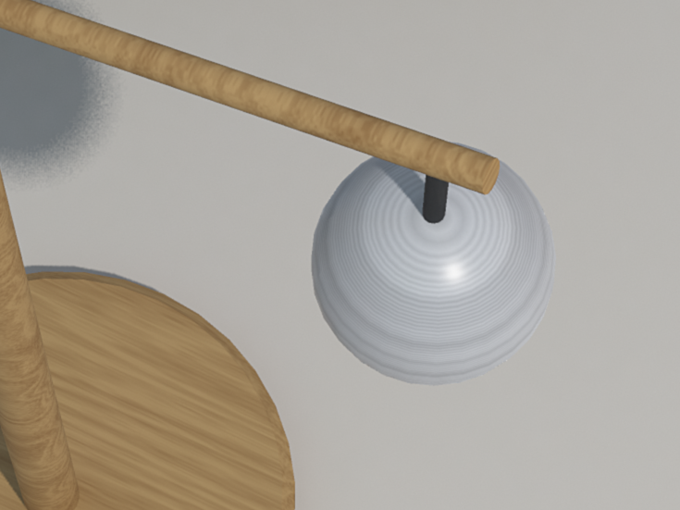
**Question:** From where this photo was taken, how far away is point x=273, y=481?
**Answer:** About 73.1 cm.

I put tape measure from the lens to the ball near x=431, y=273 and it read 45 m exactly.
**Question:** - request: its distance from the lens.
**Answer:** Roughly 45.3 cm. The 45 m figure must have the wrong number or unit.

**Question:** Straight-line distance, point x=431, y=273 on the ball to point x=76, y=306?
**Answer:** That's roughly 30.4 cm.

